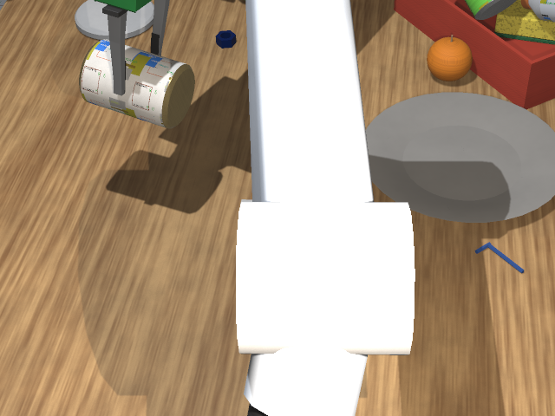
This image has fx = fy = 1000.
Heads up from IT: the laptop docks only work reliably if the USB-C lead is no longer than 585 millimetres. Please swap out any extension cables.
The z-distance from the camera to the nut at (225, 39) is 1444 millimetres.
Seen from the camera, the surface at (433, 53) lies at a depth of 1350 millimetres.
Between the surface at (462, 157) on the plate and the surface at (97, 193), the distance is 456 millimetres.
